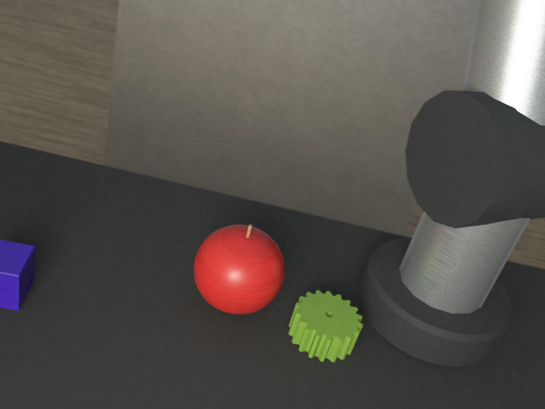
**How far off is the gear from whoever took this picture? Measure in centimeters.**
approx. 47.8 centimetres

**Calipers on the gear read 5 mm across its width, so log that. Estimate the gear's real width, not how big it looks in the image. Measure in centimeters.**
5 mm can't be right. It looks like about 5 centimetres.

